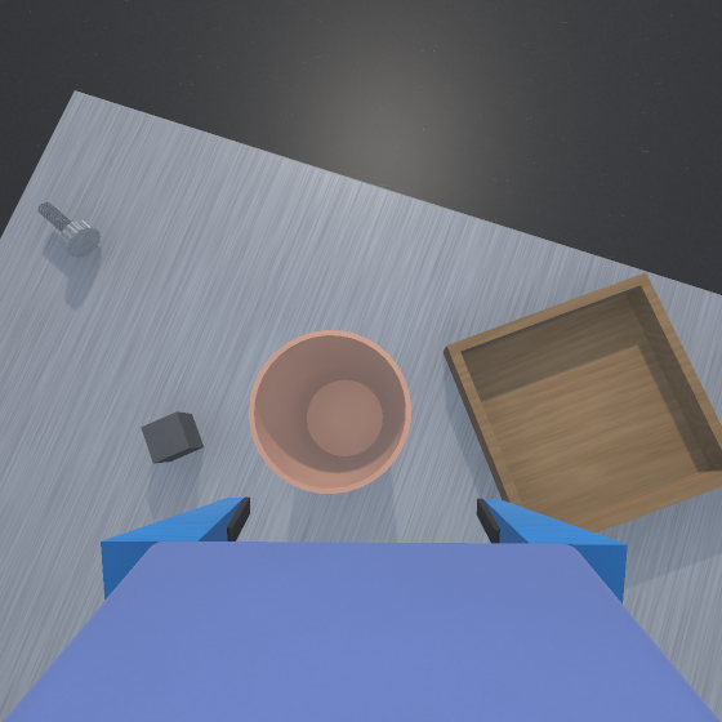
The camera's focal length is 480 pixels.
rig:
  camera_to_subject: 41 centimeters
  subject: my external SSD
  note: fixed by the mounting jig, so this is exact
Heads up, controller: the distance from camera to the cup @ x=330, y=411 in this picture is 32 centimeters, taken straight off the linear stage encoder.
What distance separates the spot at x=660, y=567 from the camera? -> ~30 centimeters
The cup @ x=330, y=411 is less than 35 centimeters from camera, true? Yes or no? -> Yes
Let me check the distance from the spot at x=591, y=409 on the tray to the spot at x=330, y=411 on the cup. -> ~17 centimeters
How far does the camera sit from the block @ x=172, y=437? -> ~30 centimeters
